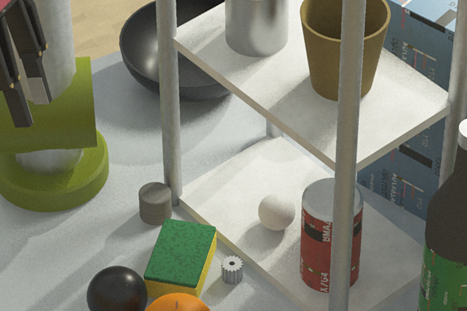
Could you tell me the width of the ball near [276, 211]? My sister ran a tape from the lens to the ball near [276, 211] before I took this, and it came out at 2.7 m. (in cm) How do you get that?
Distance = 270.0 cm (given)
Edges: (258, 211), (295, 211)
Size in pixels = 295 - 258 = 37 px
Focal length: about 1760 px
Physical size = distance * size in pixels / focal length = 270.0 * 37 / 1760 = 5.7 cm
